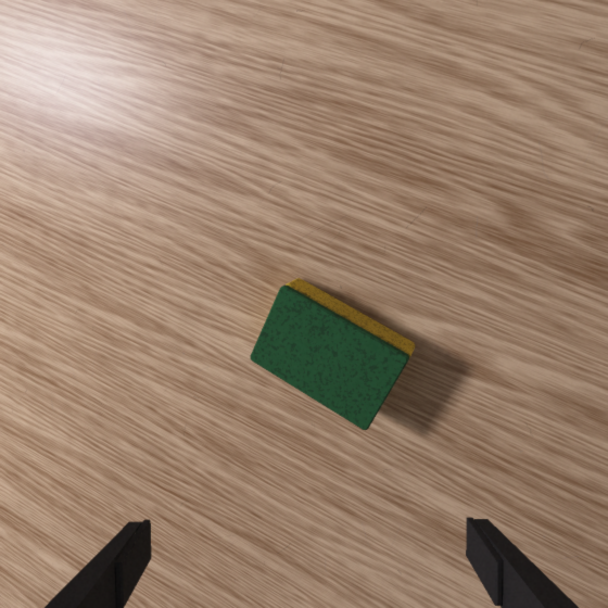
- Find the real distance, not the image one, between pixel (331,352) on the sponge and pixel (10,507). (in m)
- Roughly 0.425 meters.
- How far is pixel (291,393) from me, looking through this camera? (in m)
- Roughly 0.362 meters.
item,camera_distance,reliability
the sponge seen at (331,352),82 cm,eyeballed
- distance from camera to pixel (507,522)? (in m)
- Roughly 0.326 meters.
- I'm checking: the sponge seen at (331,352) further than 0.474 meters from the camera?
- Nope.
